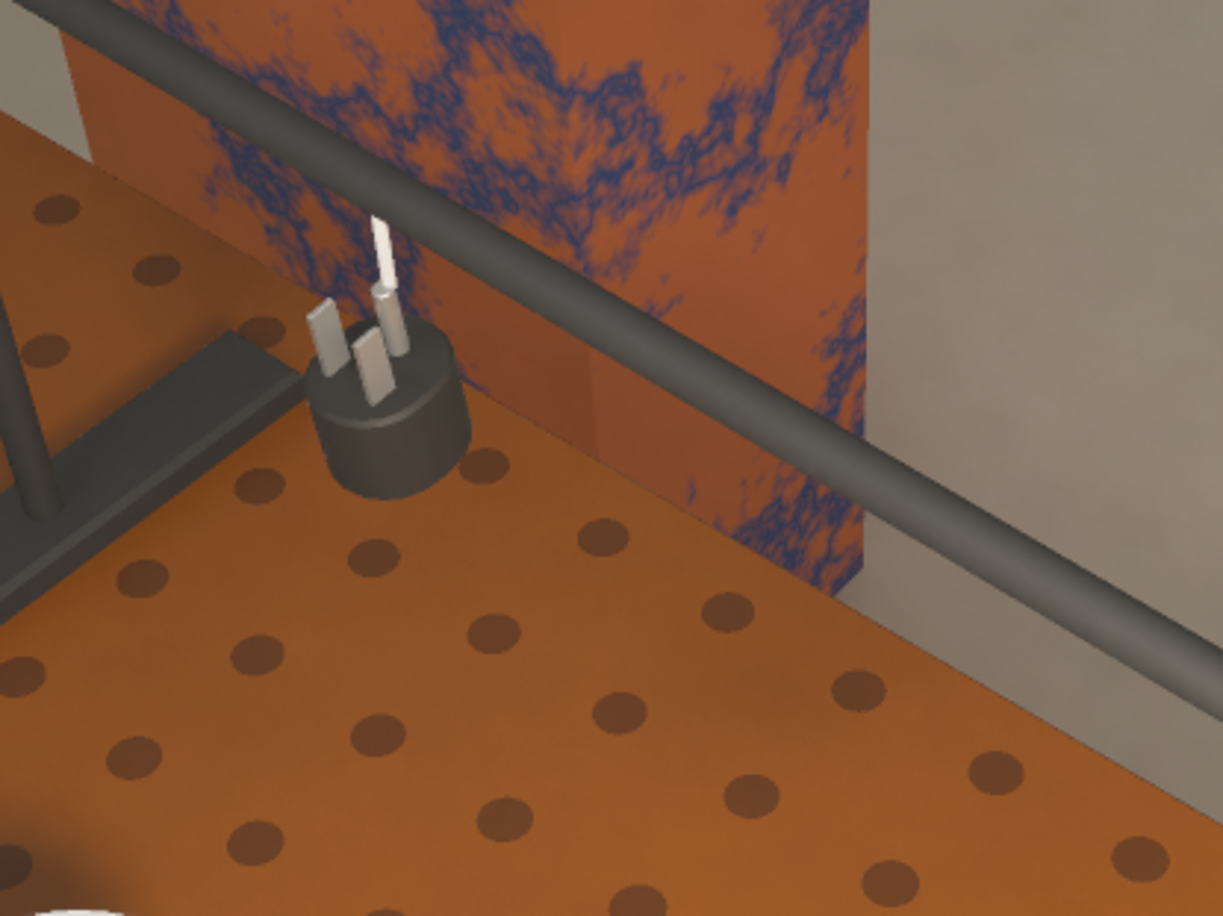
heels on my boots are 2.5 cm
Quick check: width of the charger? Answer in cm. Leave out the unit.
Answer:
3
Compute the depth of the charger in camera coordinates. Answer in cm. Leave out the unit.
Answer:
56.4
